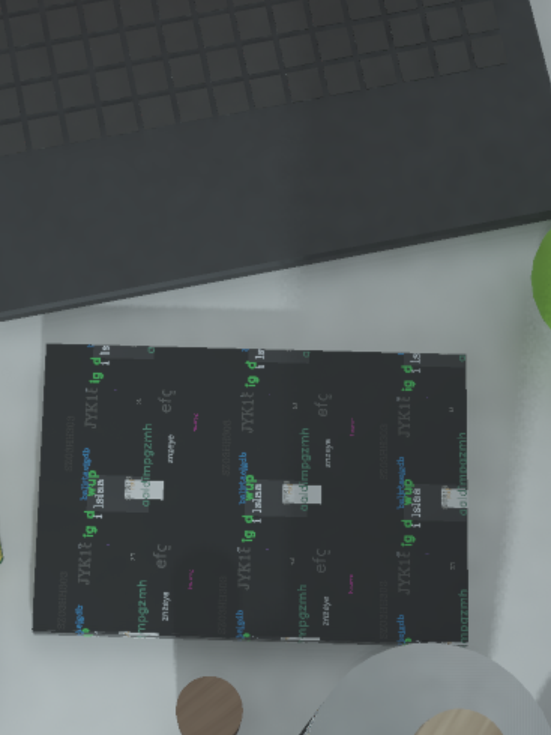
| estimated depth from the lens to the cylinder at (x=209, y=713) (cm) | 85.9 |
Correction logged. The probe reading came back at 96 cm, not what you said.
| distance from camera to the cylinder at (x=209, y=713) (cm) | 96 |
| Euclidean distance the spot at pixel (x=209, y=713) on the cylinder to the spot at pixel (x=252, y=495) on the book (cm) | 12.8 |
